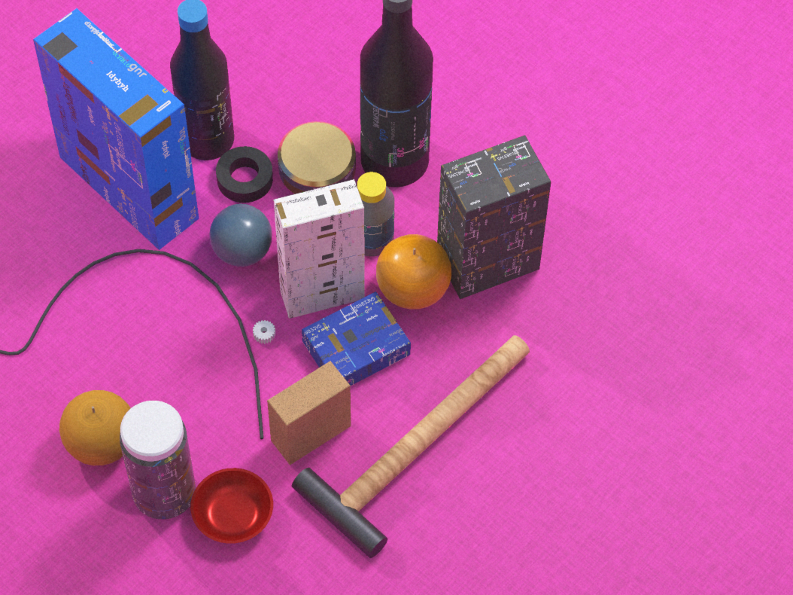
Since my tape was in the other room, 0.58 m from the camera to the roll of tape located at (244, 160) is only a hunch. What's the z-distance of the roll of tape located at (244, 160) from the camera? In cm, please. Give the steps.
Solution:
True size ≈ 6.0 cm
Endpoints: (216, 174), (271, 174)
Apparent size = 271 − 216 = 55 px
Focal length ≈ 2170 px
Depth = focal length × true size / apparent size = 2170 × 6.0 / 55 = 236.7 cm
